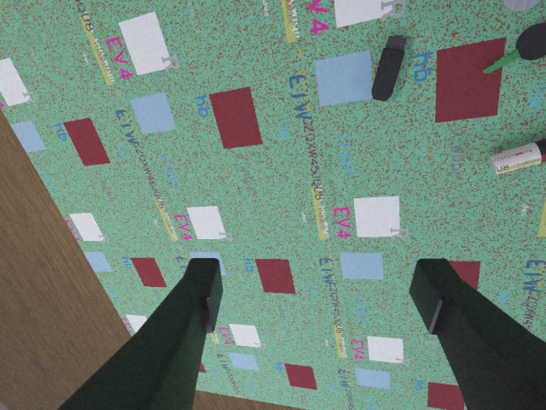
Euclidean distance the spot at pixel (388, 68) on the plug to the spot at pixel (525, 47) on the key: 9.5 cm
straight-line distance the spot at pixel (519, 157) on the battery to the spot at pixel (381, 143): 10.8 cm
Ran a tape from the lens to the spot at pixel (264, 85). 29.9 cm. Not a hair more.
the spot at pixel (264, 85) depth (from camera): 29.9 cm
